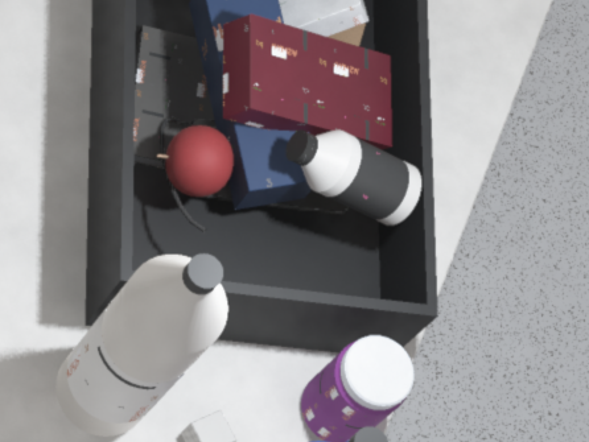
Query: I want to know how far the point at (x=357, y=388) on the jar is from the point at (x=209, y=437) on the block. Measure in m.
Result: 0.14 m
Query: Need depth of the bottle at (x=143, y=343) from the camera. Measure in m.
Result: 2.19 m
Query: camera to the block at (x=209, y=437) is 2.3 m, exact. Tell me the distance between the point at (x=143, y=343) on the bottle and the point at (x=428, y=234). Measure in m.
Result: 0.35 m
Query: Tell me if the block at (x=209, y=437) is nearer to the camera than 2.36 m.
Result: yes
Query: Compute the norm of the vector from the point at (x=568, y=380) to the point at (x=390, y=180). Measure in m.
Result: 0.96 m
